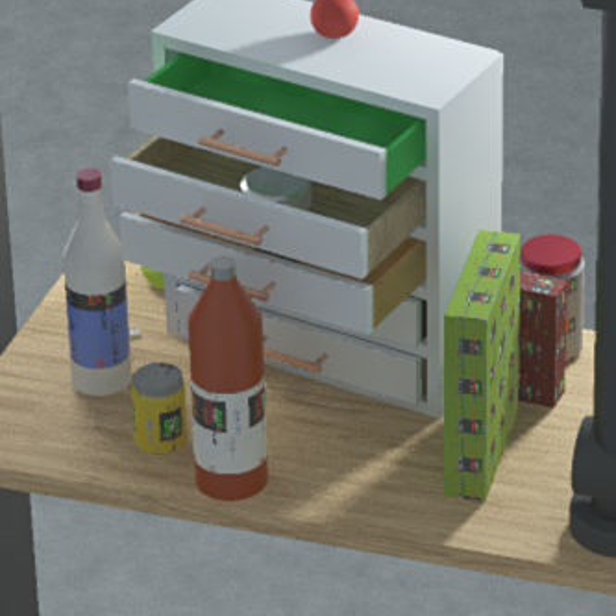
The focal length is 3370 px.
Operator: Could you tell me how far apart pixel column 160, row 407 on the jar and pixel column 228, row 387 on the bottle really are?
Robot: 0.16 m
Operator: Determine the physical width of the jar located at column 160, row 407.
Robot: 0.06 m
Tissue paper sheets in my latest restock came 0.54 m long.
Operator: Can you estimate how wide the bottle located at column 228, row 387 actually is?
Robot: 0.08 m
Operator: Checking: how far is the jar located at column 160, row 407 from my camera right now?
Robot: 4.09 m
